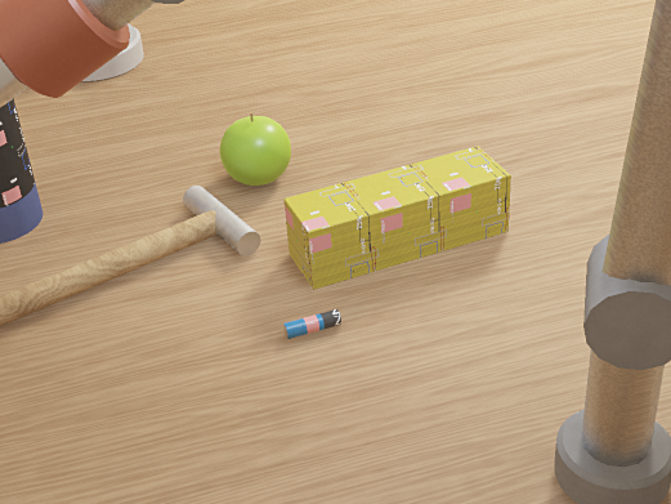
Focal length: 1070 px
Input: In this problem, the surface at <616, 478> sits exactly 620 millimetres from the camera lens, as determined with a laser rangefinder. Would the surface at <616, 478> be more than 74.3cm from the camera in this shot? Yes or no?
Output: No
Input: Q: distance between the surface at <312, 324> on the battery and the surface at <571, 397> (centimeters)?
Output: 19.1cm
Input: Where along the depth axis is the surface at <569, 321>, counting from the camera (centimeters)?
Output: 78.3cm
